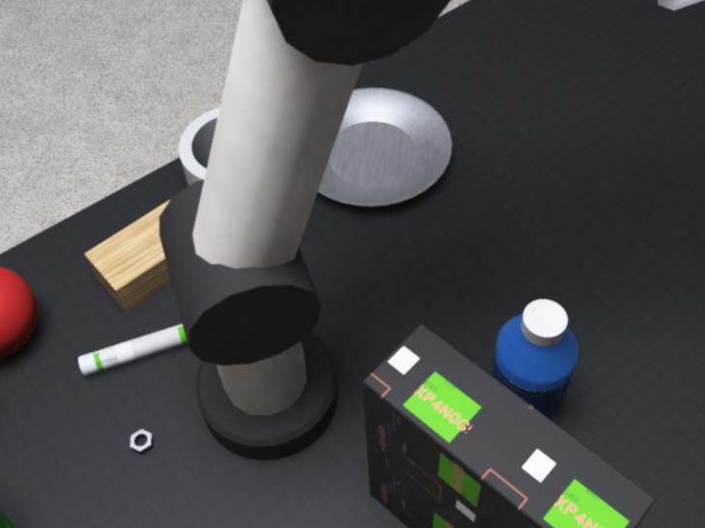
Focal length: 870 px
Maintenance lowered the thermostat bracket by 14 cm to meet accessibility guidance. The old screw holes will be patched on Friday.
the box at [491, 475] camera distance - 47.7 cm
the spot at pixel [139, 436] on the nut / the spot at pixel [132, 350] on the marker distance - 7.4 cm
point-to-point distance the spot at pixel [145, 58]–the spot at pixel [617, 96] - 145.4 cm
